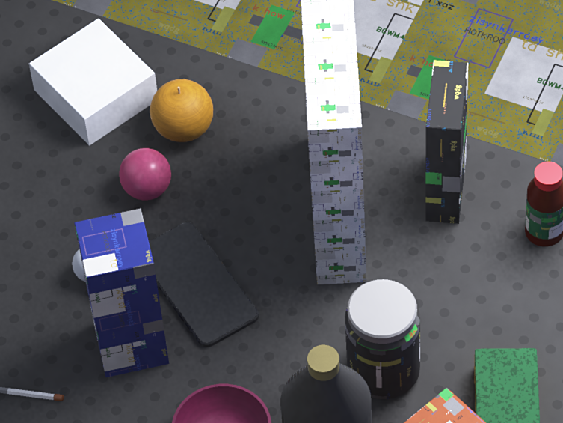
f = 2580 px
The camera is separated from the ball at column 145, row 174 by 2.88 metres.
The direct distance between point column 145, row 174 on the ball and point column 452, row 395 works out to 0.48 metres.
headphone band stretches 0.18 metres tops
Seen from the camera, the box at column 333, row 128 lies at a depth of 2.61 metres.
